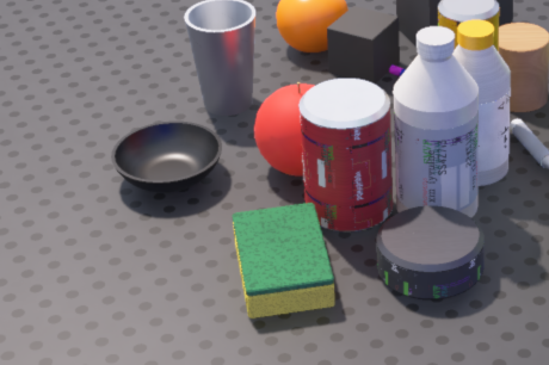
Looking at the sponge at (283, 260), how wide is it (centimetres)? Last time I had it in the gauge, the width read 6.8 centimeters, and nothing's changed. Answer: 6.8 centimeters
